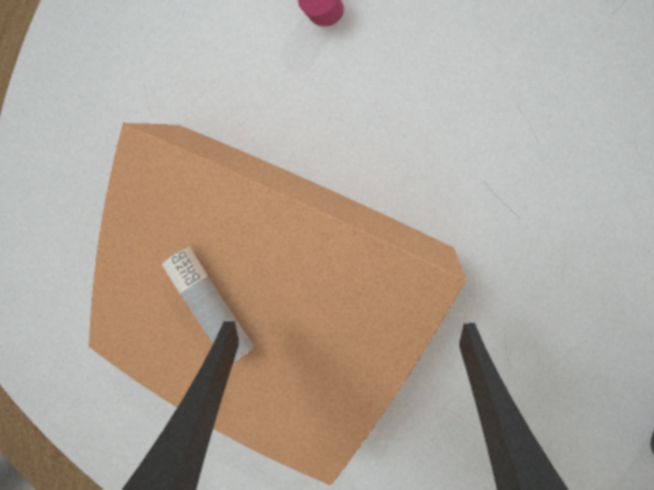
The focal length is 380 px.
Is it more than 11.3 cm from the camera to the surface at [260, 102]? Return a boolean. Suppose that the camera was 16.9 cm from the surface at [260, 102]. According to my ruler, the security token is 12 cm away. True
